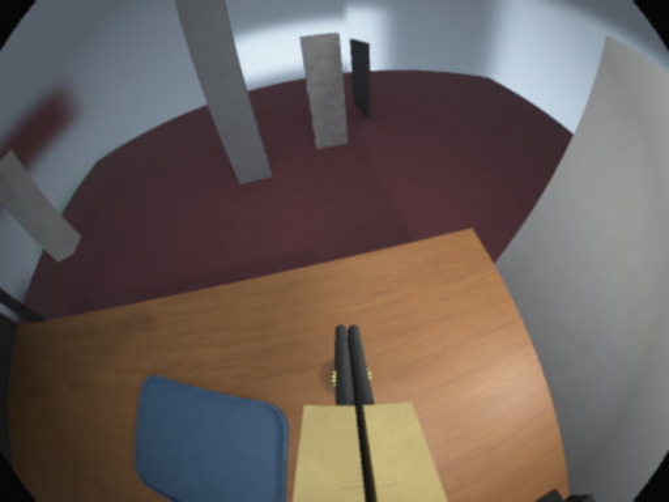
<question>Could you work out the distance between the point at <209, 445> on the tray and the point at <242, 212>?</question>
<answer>151.6 centimeters</answer>
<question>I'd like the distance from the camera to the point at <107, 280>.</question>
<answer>134.5 centimeters</answer>
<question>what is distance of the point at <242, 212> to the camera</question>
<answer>157.4 centimeters</answer>
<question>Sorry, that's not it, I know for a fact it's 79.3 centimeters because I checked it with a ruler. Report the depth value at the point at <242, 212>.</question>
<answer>79.3 centimeters</answer>
